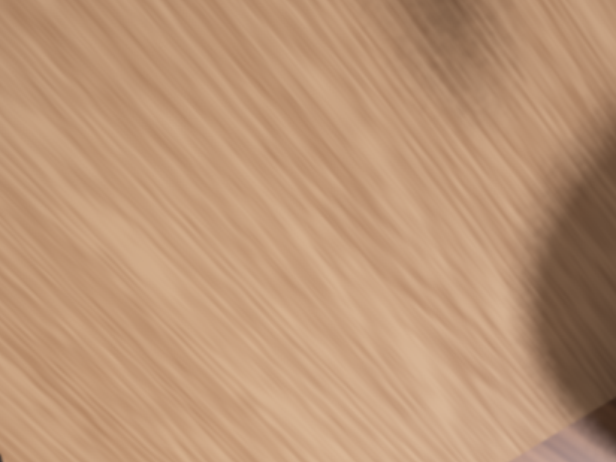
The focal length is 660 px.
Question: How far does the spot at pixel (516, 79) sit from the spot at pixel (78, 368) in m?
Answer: 0.121

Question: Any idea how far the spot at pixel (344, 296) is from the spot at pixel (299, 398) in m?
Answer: 0.029

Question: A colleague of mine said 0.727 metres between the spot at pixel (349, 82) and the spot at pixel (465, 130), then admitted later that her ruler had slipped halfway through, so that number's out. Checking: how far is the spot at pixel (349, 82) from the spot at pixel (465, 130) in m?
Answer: 0.026

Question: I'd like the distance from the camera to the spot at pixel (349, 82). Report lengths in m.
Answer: 0.136

